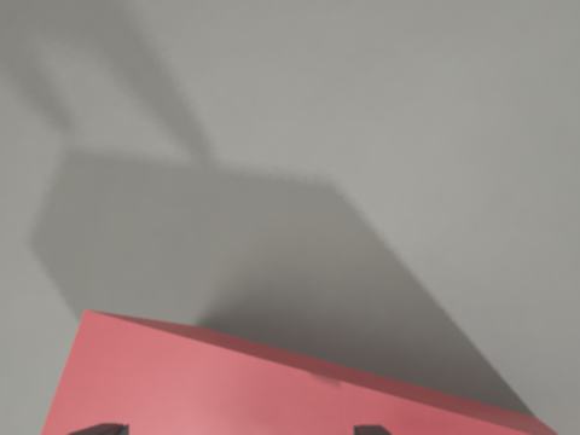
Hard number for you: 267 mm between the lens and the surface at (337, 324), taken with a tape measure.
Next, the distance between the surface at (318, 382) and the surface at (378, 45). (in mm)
234 mm

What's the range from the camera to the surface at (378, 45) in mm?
313 mm

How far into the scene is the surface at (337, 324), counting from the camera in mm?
267 mm

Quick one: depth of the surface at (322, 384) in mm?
172 mm

